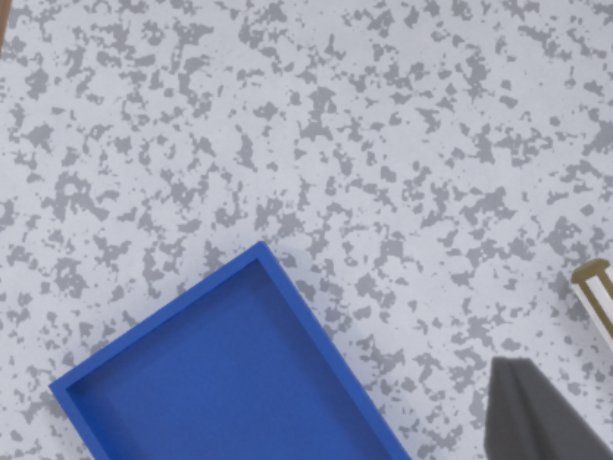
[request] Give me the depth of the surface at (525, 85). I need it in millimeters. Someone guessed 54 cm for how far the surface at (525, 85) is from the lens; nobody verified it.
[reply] 360 mm.
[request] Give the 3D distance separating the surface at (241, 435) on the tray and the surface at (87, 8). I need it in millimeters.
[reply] 236 mm.
